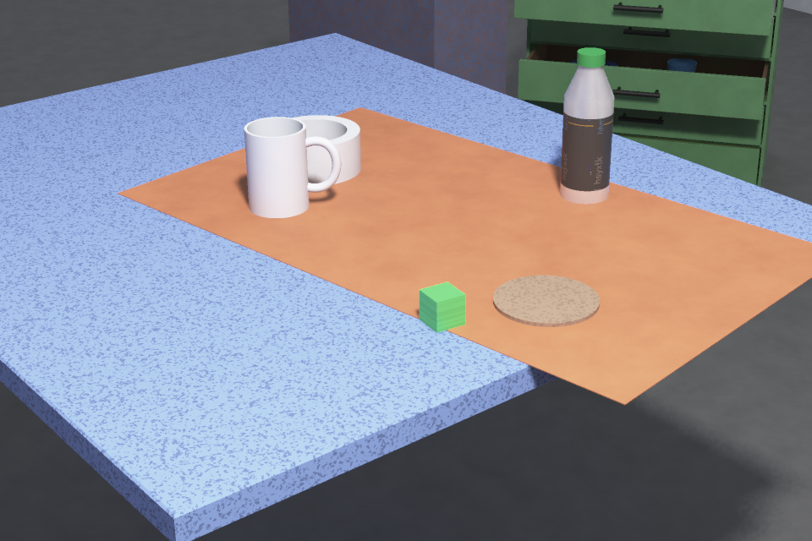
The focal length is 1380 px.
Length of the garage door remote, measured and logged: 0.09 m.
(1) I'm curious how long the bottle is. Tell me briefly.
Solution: Maybe 0.17 m.
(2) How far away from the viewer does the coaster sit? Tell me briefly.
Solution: Close to 1.3 m.
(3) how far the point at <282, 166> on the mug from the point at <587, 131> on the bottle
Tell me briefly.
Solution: Just about 0.33 m.
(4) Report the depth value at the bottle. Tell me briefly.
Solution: About 1.48 m from the camera.
